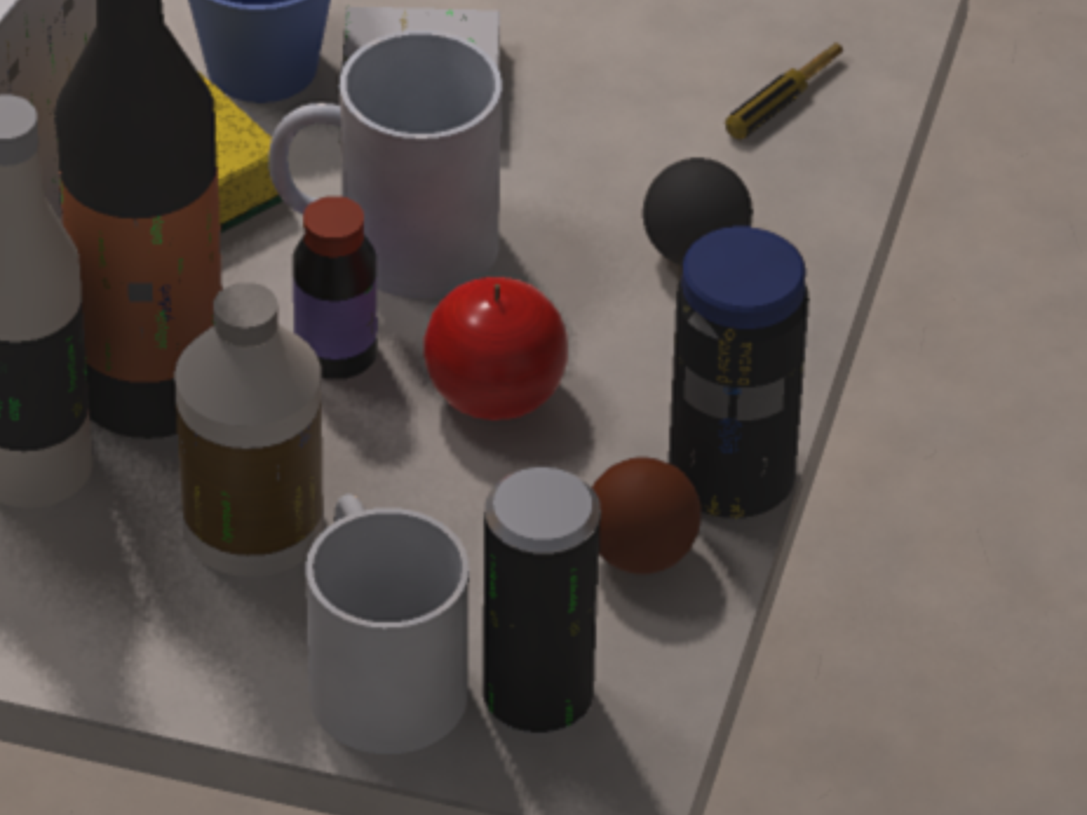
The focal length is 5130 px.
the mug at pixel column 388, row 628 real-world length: 11 cm.
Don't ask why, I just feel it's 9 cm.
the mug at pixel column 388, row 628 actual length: 11 cm.
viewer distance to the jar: 244 cm.
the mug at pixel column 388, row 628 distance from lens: 234 cm.
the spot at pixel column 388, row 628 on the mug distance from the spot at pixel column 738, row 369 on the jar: 22 cm.
